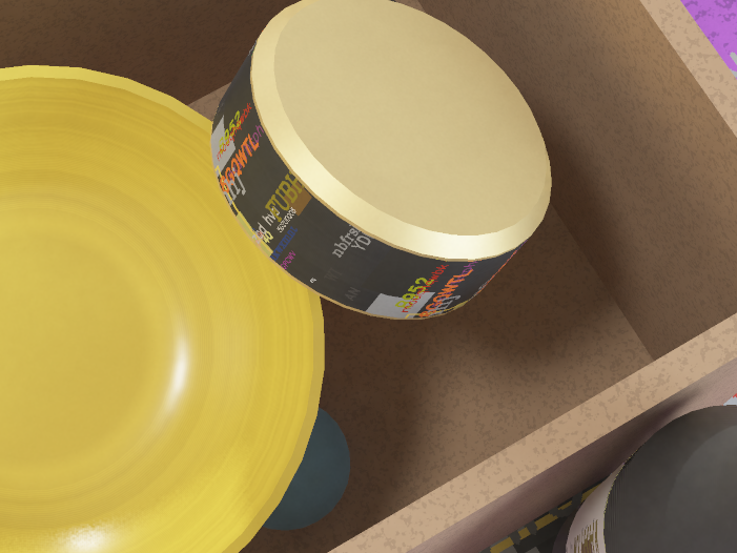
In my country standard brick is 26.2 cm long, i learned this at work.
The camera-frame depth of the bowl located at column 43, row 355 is 40.4 cm.
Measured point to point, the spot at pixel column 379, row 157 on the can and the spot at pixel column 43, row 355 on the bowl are 11.3 cm apart.
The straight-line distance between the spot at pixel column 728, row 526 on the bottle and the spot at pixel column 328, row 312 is 22.4 cm.
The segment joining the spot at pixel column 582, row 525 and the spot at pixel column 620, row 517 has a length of 6.7 cm.
